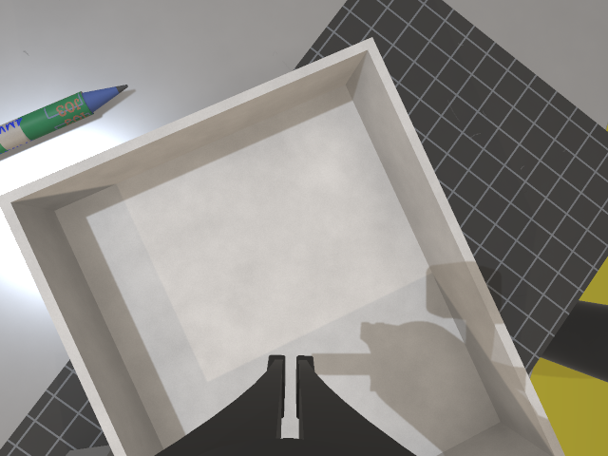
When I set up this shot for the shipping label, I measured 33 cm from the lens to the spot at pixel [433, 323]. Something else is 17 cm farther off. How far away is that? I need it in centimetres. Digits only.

50

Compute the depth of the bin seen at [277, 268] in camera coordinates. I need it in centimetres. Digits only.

31.6

